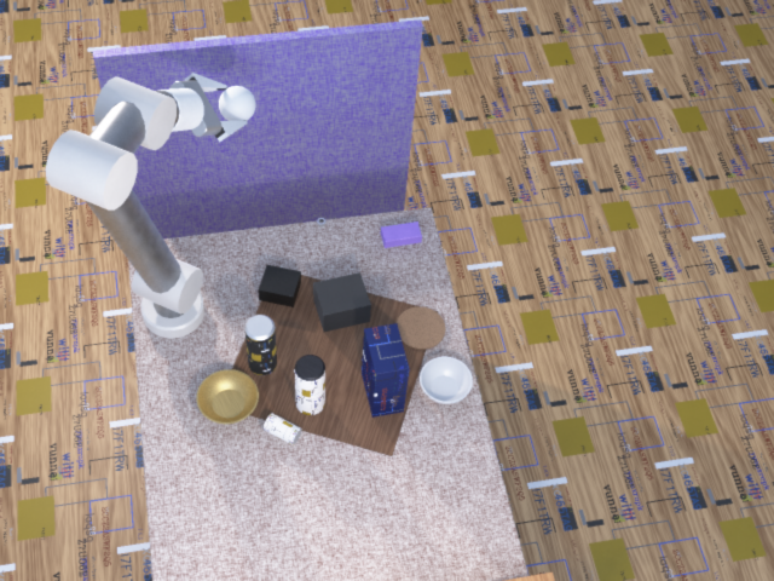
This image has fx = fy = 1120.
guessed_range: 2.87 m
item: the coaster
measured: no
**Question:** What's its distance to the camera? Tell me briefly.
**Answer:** 2.15 m or so.

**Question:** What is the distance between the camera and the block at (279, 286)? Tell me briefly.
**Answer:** Roughly 2.15 m.

